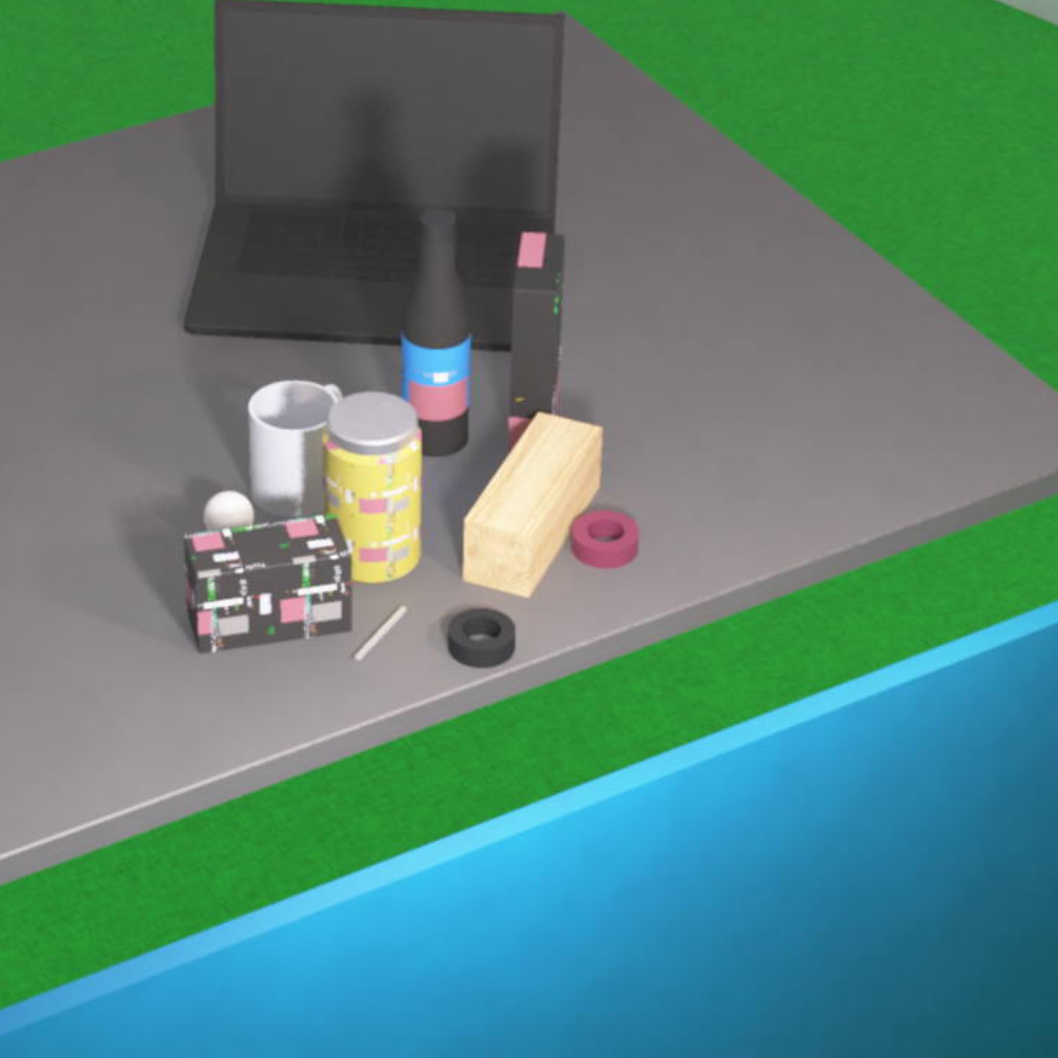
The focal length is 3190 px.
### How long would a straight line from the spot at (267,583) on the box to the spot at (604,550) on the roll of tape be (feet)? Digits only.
1

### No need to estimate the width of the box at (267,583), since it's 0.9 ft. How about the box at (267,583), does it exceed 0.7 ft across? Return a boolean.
true

